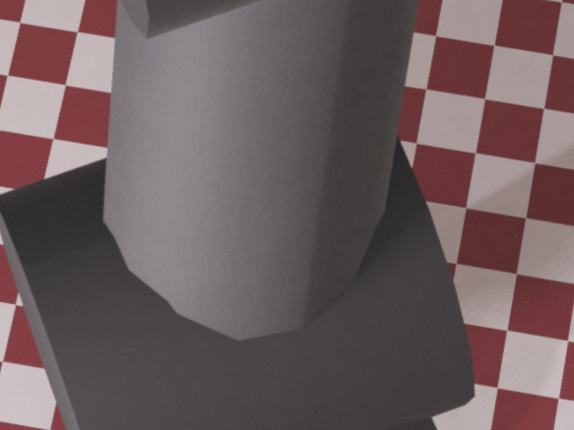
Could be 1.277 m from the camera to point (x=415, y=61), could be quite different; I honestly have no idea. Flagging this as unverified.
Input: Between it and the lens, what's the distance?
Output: 1.275 m
